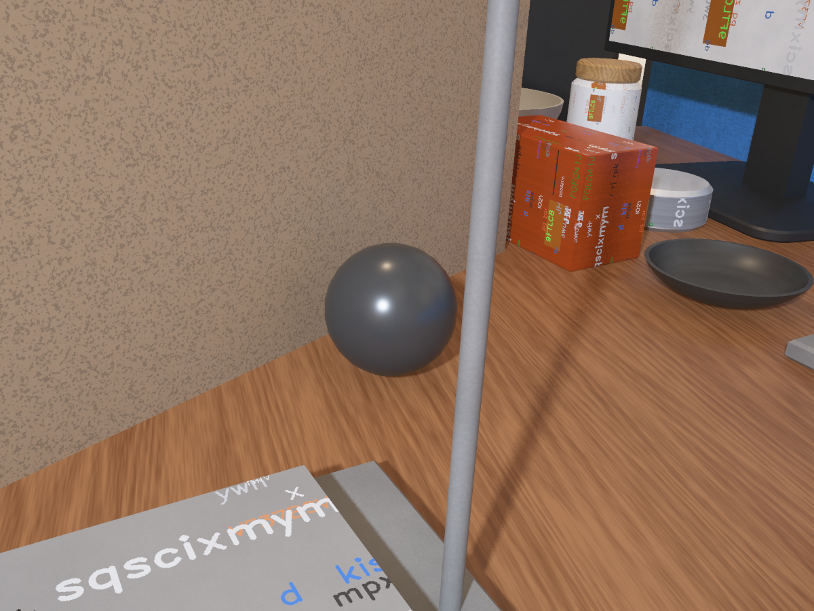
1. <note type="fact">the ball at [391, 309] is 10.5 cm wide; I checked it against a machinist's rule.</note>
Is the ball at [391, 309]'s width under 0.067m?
nope
